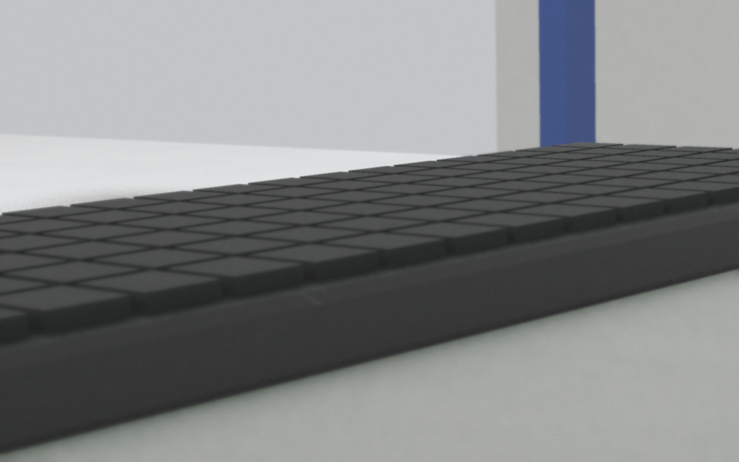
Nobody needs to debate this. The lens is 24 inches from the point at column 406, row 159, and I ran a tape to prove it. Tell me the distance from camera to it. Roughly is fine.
24 inches.
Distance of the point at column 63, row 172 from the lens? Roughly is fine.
23 inches.
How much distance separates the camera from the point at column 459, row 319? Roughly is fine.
10 inches.
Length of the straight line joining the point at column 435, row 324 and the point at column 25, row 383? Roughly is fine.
3 inches.
